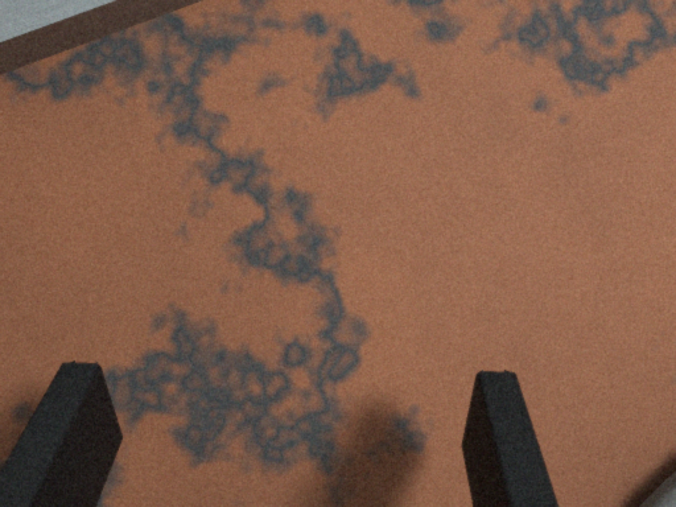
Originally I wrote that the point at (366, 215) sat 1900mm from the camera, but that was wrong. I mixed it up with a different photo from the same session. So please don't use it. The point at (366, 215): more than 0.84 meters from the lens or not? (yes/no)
No
